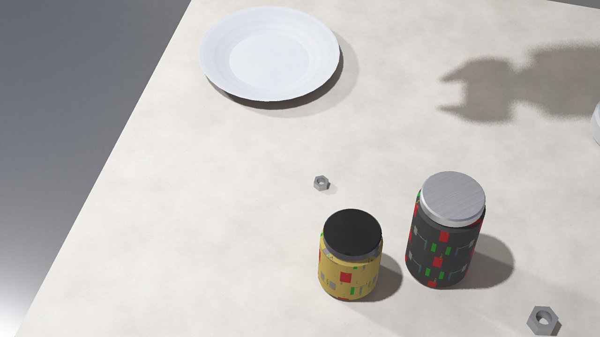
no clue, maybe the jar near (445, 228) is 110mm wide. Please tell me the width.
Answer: approximately 82mm
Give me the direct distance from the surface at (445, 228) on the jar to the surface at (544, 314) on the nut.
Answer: approximately 190mm
